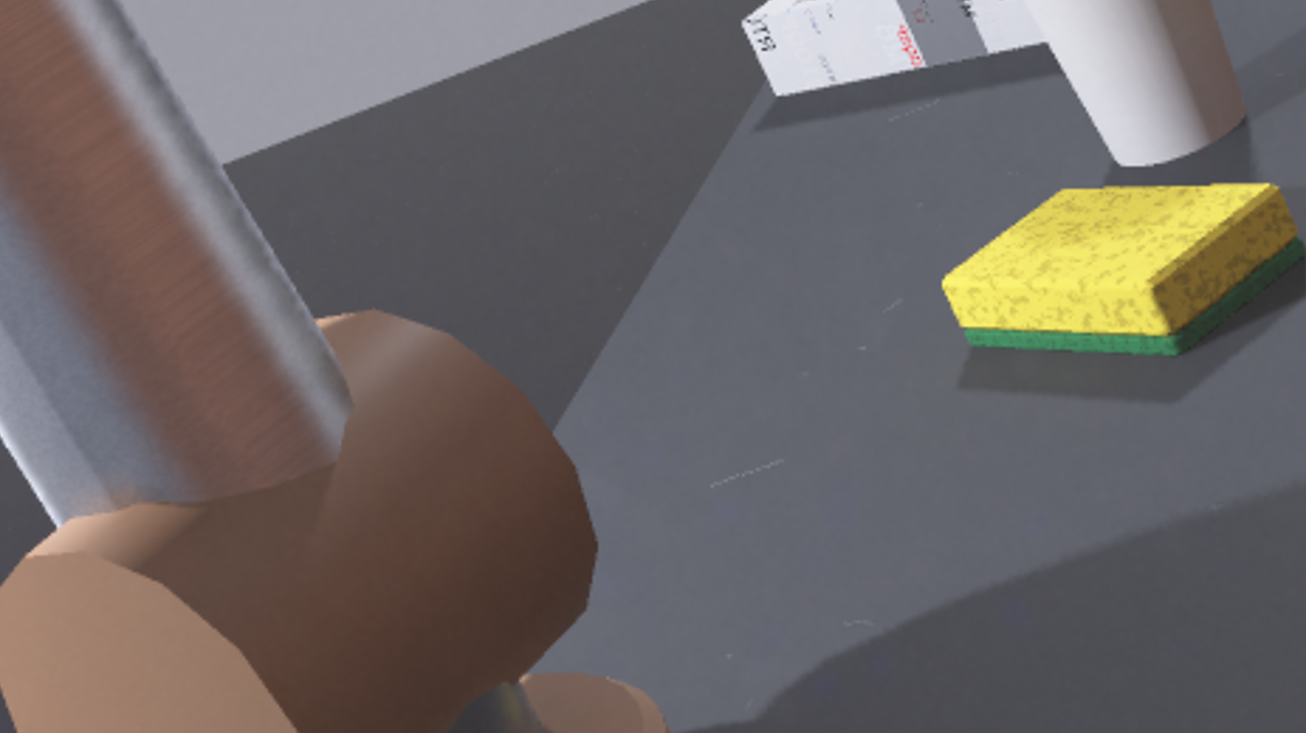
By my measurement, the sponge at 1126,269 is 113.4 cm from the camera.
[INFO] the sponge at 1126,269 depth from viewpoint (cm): 113.4
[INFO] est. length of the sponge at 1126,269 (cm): 14.3
